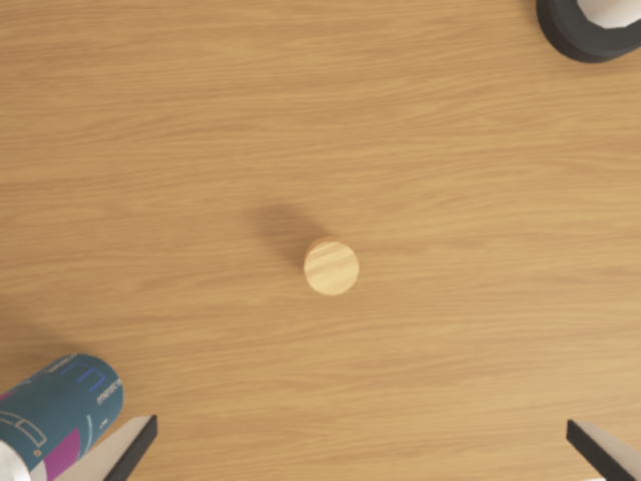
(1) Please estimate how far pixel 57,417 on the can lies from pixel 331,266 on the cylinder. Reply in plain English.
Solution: 19.2 cm or so.
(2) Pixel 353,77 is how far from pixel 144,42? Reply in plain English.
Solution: About 15.4 cm.
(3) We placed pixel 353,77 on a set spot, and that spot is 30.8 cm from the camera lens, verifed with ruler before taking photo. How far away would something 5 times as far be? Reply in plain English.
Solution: It works out to 154 cm.
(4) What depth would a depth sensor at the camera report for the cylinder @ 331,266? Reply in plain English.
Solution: That's 28.6 cm.
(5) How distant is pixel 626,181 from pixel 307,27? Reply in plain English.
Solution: It comes to 25.3 cm.
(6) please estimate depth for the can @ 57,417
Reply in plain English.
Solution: 24.9 cm from the camera.
